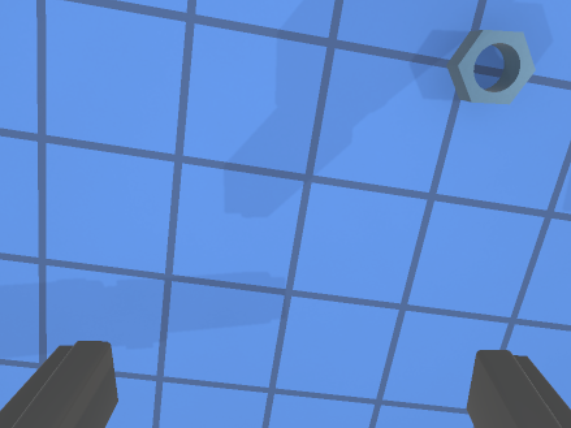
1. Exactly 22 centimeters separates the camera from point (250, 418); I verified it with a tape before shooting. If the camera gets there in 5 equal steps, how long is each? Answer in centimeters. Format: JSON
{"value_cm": 4.4}
